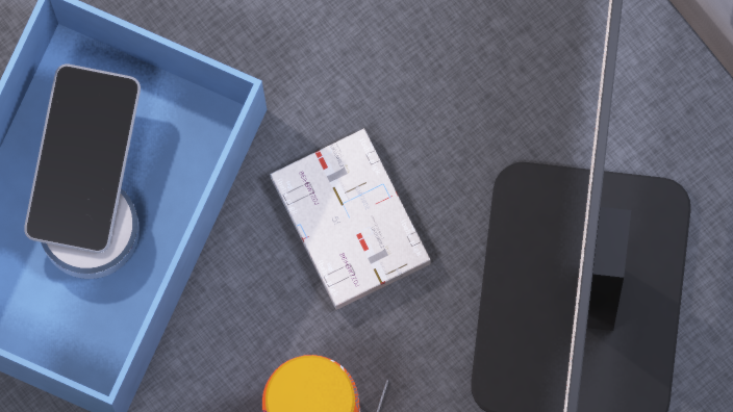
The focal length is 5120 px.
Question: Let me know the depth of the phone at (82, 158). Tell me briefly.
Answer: That's 434 centimetres.

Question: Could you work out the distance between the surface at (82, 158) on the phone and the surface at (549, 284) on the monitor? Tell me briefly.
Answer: They're about 41 centimetres apart.

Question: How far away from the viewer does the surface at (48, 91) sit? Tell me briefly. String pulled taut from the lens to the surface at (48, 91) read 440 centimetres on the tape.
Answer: No need to estimate: it's 440 centimetres.

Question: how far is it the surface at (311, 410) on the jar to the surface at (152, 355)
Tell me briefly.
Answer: It comes to 20 centimetres.

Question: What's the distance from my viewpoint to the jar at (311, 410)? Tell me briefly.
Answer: 422 centimetres from the camera.

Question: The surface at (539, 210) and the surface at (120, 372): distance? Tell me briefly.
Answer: I get 40 centimetres.

